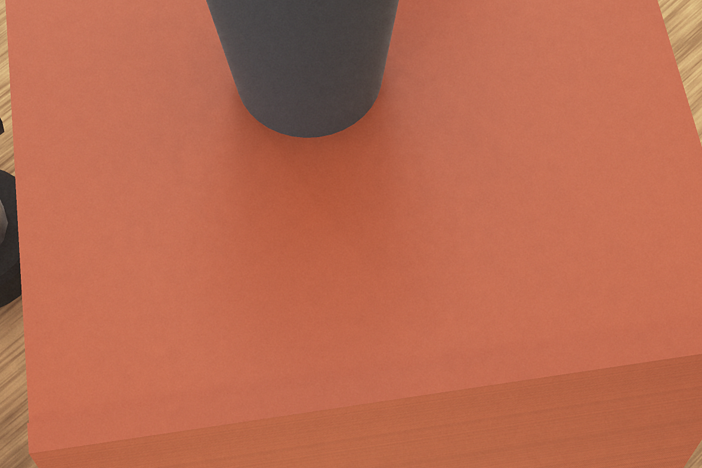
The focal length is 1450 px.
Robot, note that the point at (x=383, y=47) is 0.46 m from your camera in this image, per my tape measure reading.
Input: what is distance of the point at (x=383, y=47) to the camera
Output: 0.46 m.
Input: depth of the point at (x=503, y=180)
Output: 0.481 m.
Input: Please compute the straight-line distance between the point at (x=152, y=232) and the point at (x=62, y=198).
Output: 0.033 m.
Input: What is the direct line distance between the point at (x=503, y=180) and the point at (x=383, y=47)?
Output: 0.062 m.
